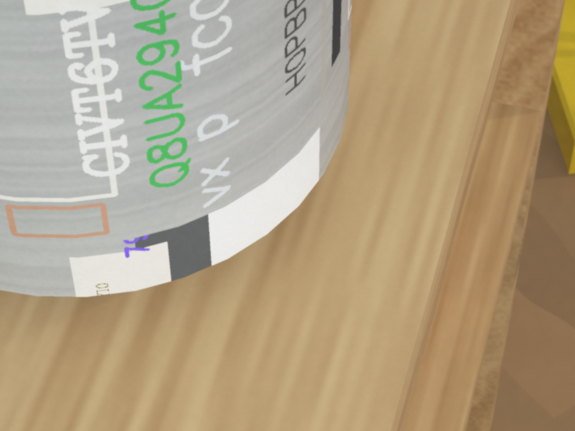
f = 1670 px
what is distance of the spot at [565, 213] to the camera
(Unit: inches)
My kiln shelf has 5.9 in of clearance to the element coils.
Approx. 31.4 in.

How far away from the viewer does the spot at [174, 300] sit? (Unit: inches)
Approx. 10.1 in.

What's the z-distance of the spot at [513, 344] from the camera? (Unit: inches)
Approx. 29.5 in.

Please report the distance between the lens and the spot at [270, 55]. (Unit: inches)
Approx. 9 in.

